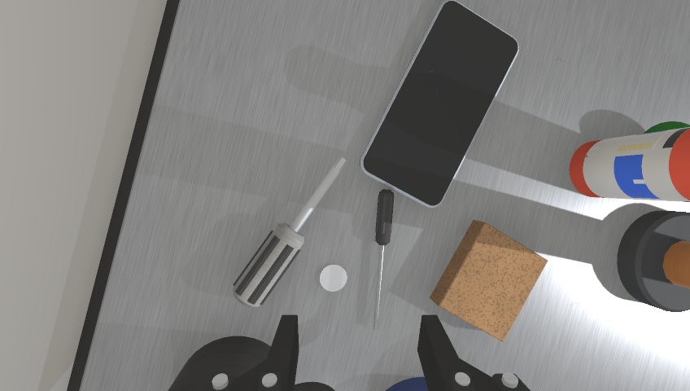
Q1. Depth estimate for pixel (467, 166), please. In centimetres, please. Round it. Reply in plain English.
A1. The camera is separated from pixel (467, 166) by 29 centimeters.

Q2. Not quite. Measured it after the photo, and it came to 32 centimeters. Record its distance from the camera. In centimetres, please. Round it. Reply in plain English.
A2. The range from the camera to pixel (467, 166) is 32 centimeters.

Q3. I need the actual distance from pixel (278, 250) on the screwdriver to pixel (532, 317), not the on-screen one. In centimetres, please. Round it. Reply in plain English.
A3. The Euclidean distance from pixel (278, 250) on the screwdriver to pixel (532, 317) measures 26 centimeters.

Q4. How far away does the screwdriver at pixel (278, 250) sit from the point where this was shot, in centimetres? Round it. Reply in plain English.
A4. The distance from the camera to the screwdriver at pixel (278, 250) is 27 centimeters.

